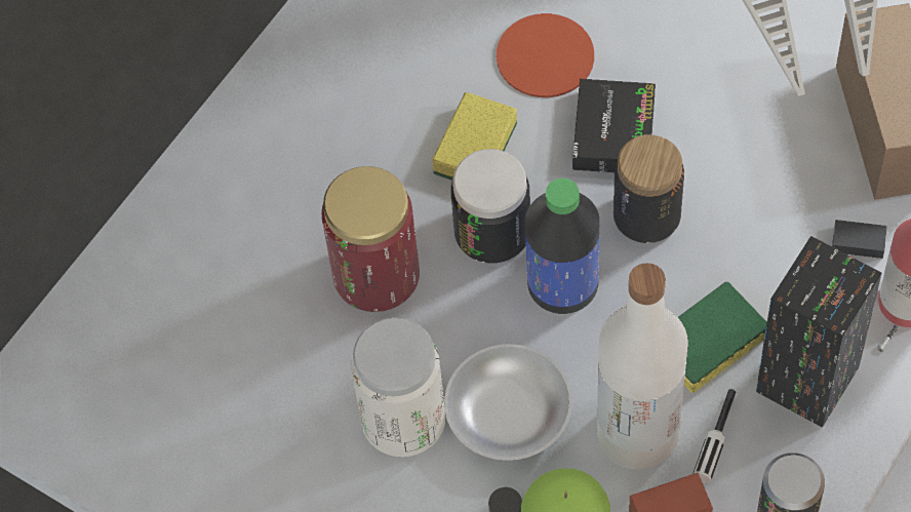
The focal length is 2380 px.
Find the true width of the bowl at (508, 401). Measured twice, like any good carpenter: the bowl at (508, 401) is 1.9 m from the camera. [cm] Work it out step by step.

Distance from the camera = 190.0 cm (your figure)
Opposite edges: (444, 402), (571, 402)
Size in pixels = 571 − 444 = 127 px
True size = distance from the camera × size in pixels / focal length = 190.0 × 127 / 2380 = 10.1 cm
